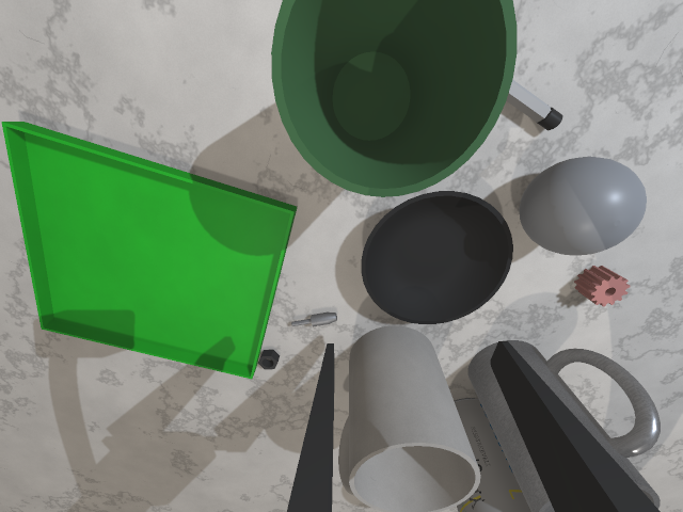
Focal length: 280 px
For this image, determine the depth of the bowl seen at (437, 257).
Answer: 210 mm
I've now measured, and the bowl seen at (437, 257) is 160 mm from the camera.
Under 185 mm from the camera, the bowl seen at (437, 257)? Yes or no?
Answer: yes
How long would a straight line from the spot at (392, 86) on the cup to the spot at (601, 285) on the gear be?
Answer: 153 mm
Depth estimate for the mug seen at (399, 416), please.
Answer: 129 mm
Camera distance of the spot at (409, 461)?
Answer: 164 mm
